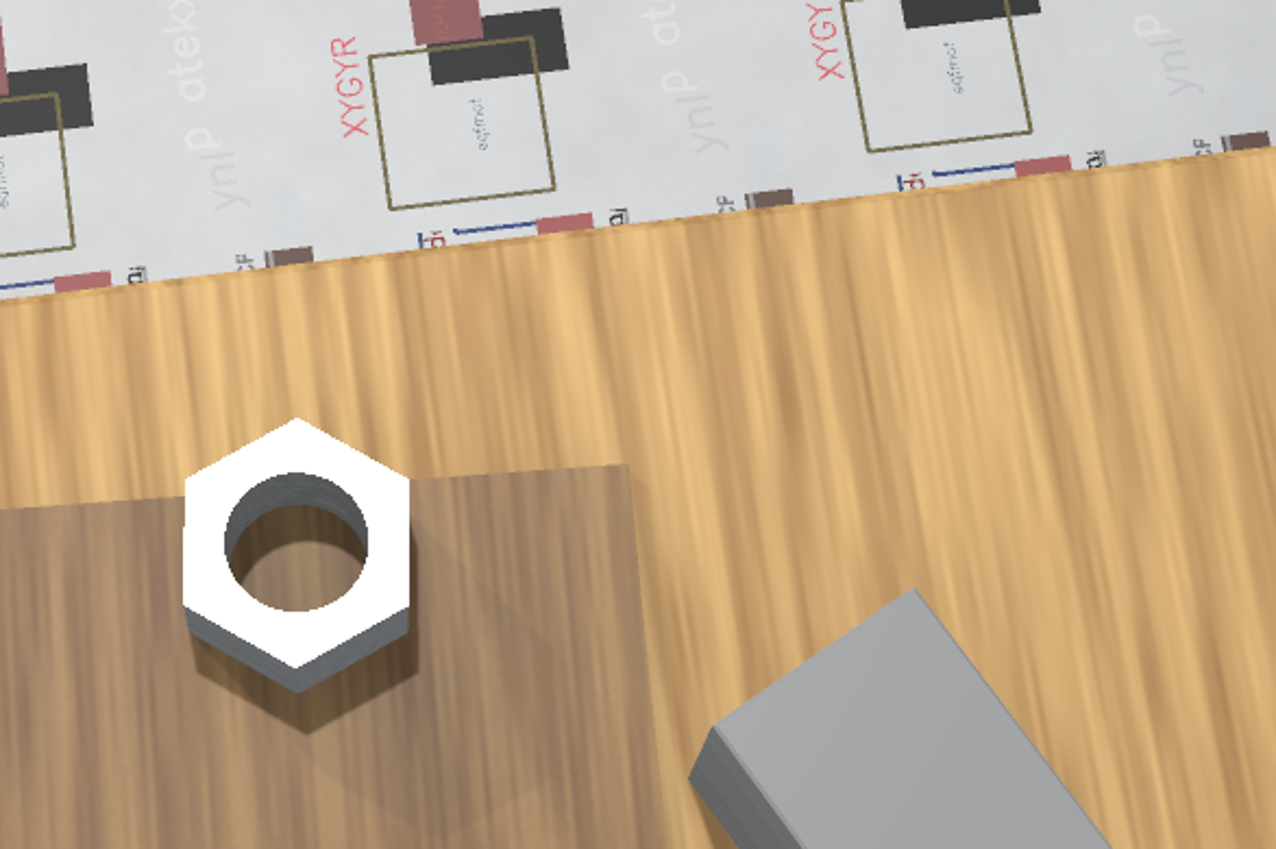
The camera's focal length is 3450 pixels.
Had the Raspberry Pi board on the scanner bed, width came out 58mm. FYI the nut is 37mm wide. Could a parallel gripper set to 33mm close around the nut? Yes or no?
no
